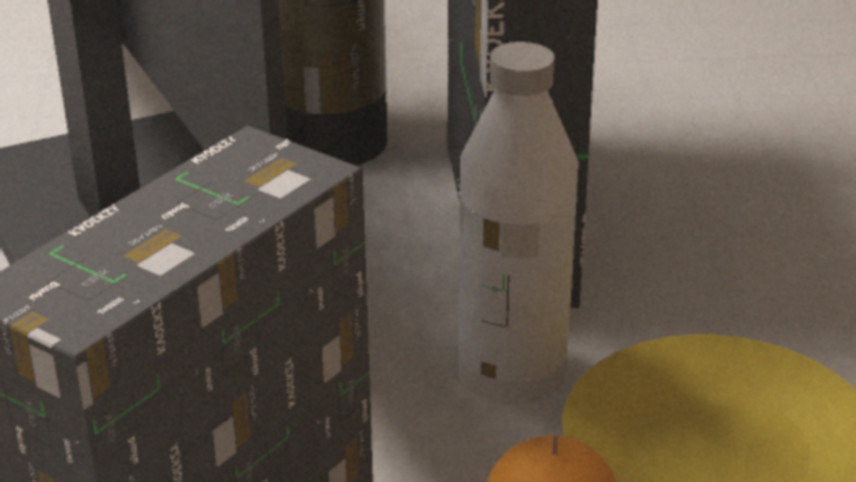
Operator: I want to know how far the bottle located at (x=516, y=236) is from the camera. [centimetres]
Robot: 81.2
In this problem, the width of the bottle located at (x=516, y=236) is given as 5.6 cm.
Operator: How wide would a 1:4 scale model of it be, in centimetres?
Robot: 1.4
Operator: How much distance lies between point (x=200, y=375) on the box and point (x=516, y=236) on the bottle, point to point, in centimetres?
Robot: 23.2
